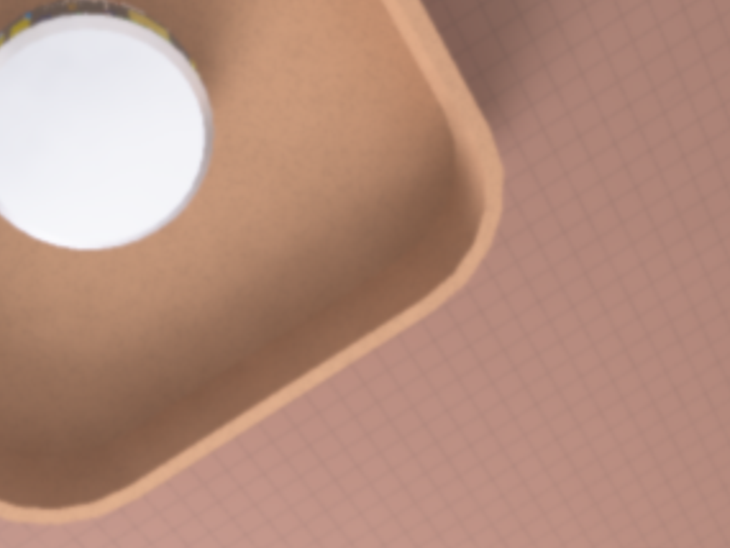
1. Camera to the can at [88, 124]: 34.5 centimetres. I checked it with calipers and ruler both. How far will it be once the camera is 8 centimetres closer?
It works out to 26.5 centimetres.
